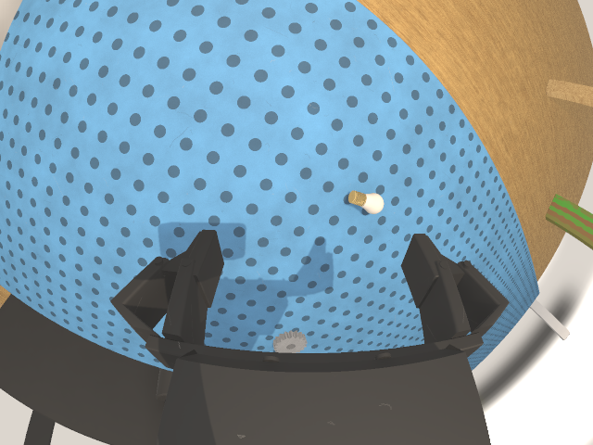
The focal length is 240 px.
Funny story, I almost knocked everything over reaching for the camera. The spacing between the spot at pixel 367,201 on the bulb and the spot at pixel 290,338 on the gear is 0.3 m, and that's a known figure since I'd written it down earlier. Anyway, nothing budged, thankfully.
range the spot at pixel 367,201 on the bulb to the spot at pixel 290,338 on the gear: 0.3 m.
